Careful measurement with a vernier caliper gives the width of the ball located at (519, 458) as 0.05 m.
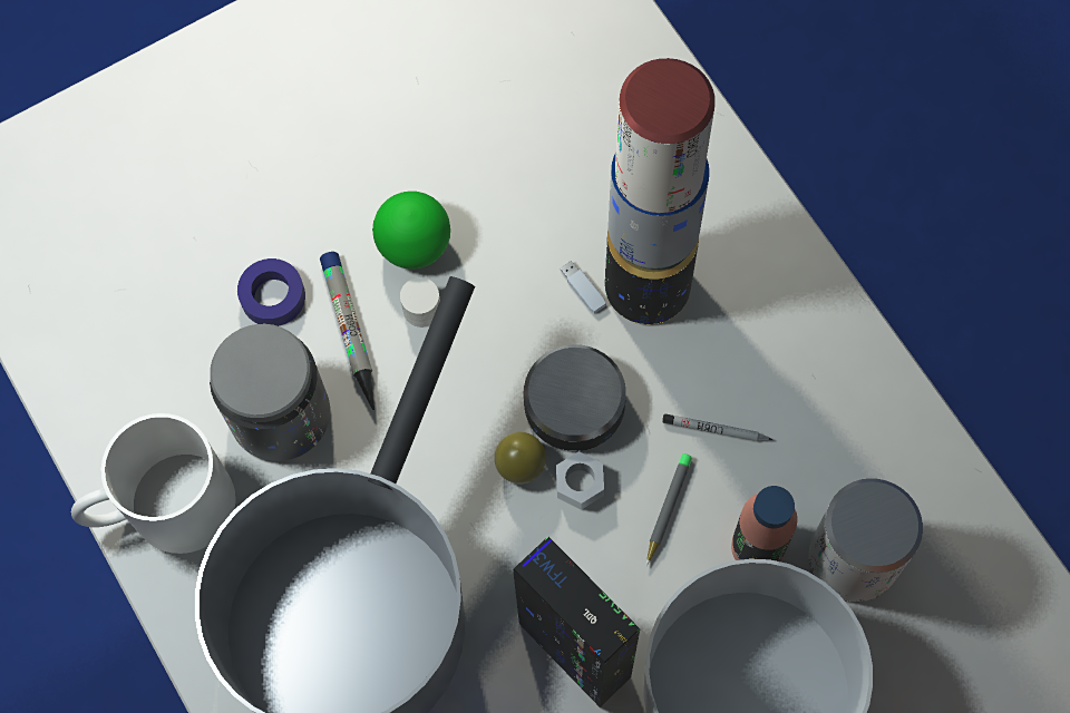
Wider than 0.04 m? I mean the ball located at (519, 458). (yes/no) yes
